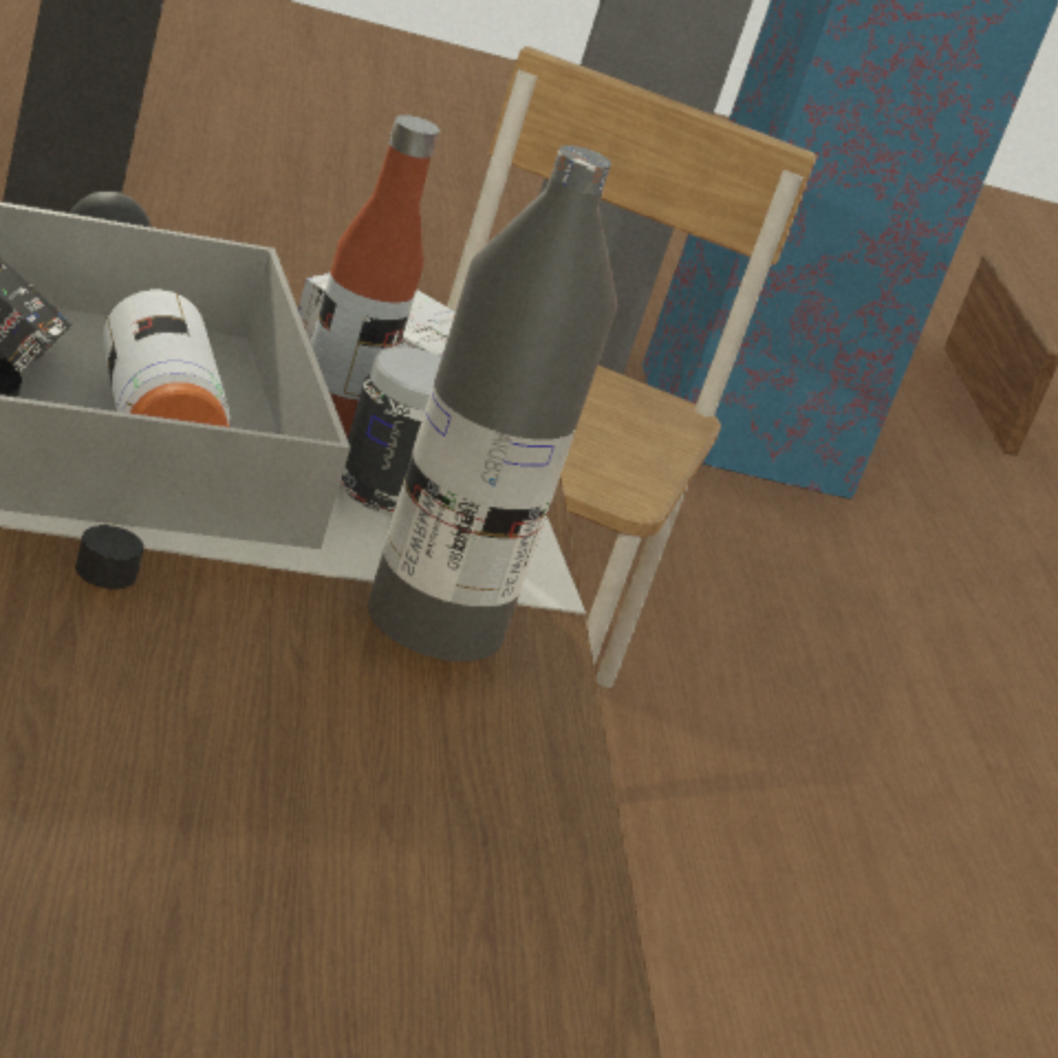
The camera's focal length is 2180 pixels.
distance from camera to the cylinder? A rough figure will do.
1.3 m
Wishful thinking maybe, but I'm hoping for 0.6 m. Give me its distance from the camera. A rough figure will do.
1.3 m
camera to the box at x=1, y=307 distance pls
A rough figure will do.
1.4 m
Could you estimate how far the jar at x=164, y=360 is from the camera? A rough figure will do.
1.4 m
